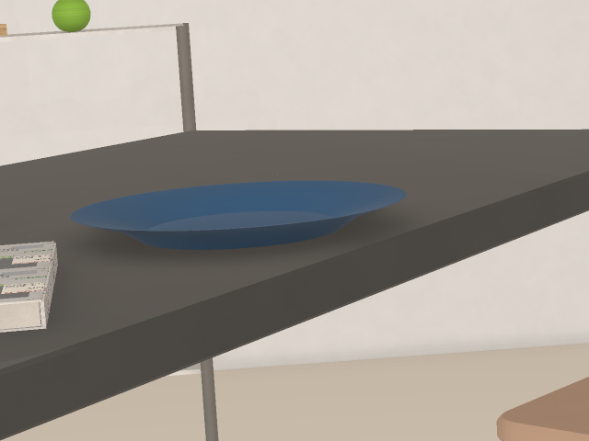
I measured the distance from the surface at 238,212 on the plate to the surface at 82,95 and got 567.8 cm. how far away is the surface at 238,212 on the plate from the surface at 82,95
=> 567.8 cm.
